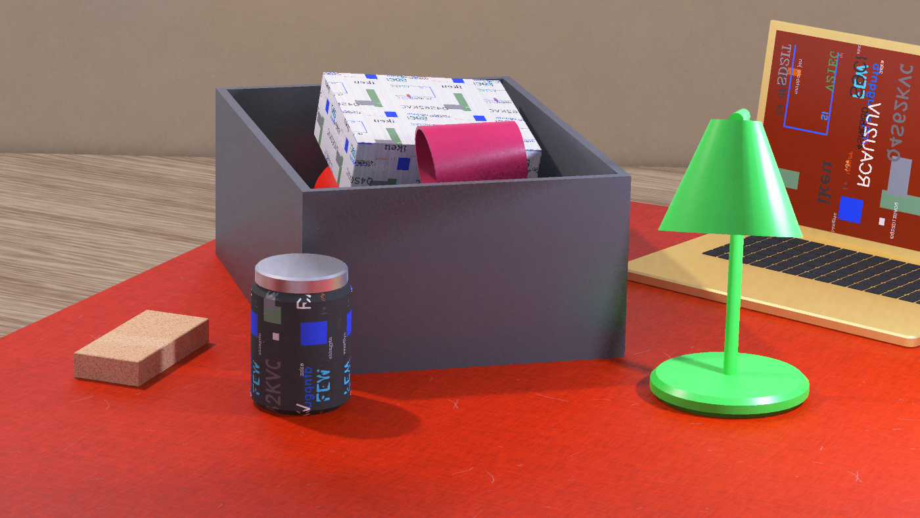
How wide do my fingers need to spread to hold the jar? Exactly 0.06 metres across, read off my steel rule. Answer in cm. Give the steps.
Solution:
True size ≈ 6.0 cm (given)
So the width is 6.0 cm.
